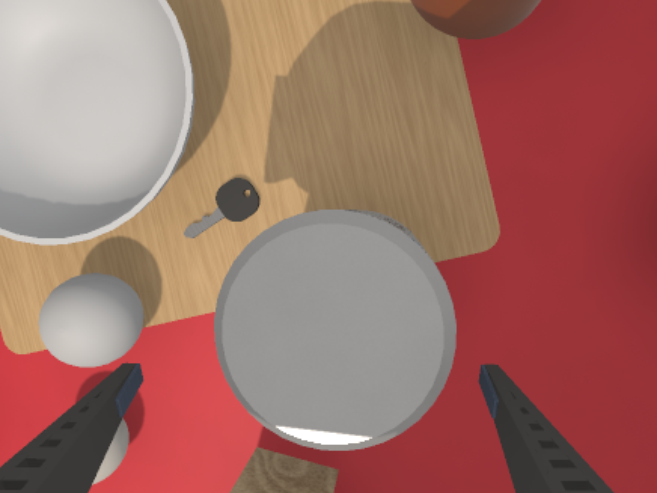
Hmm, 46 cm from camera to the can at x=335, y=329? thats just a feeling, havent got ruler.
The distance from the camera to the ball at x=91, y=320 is 22.8 cm.
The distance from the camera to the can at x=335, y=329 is 14.3 cm.
